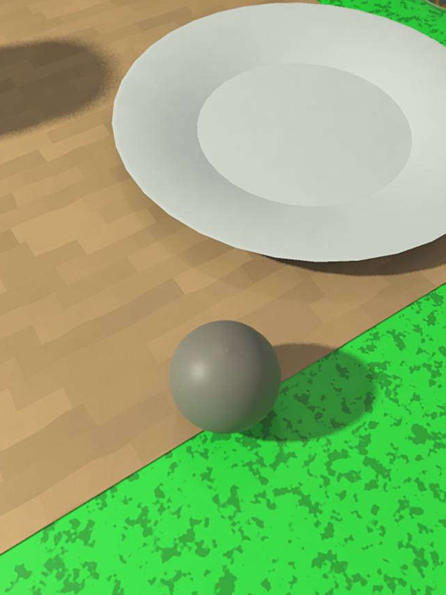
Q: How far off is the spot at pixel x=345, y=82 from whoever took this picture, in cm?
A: 33.4cm
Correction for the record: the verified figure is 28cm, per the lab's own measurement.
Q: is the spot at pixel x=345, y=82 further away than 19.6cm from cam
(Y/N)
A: Y
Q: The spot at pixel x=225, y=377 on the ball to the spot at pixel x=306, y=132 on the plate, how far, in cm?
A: 15.1cm
